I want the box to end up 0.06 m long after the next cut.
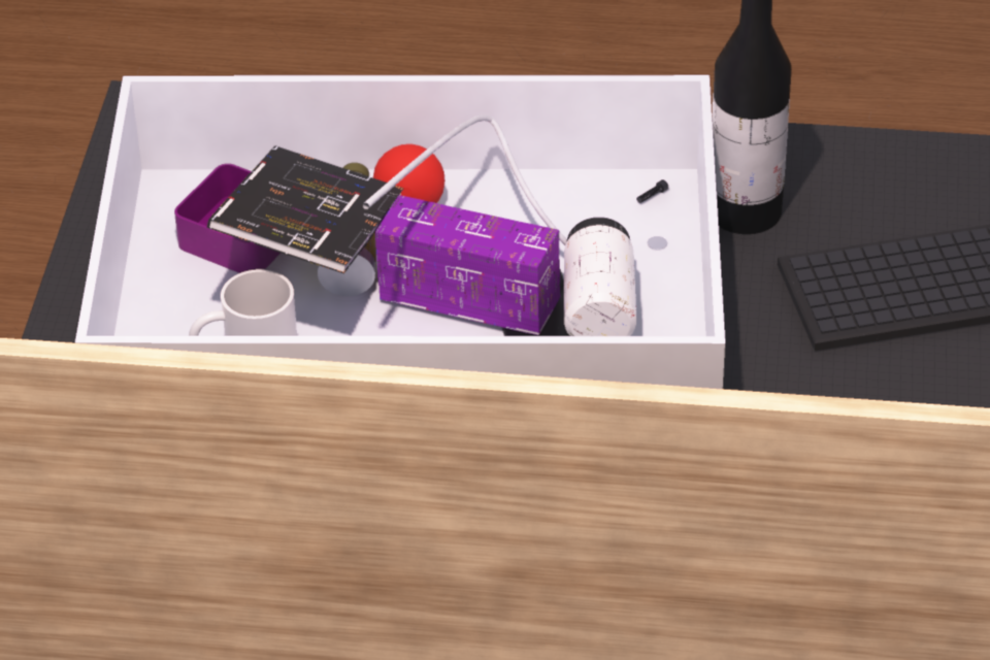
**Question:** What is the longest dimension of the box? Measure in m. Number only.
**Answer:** 0.18

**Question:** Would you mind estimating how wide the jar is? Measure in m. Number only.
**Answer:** 0.07

